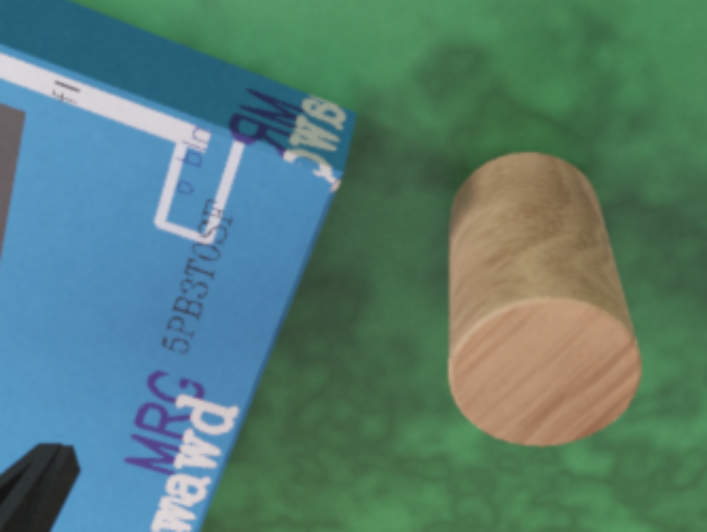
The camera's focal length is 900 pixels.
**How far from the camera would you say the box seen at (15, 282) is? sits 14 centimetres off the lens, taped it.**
14 centimetres

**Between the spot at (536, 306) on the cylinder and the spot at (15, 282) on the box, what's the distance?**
7.8 centimetres

